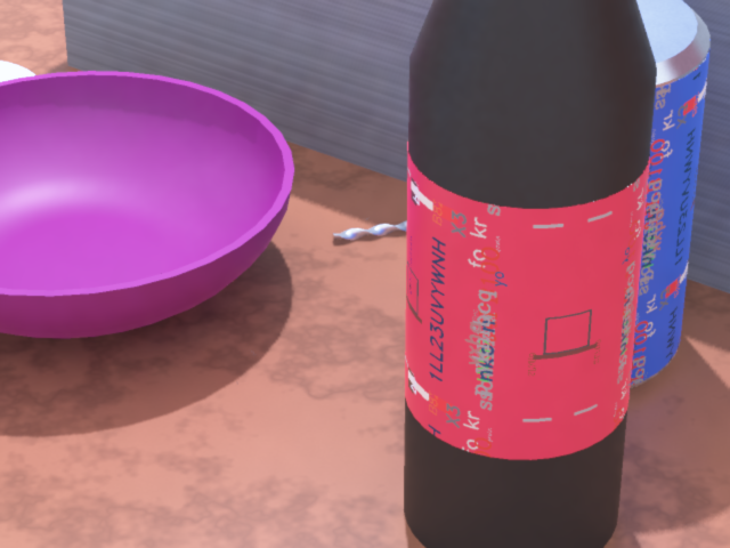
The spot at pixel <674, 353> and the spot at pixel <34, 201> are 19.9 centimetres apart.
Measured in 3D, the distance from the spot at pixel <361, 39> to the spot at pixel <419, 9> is 2.6 centimetres.
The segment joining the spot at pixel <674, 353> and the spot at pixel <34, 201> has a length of 19.9 centimetres.
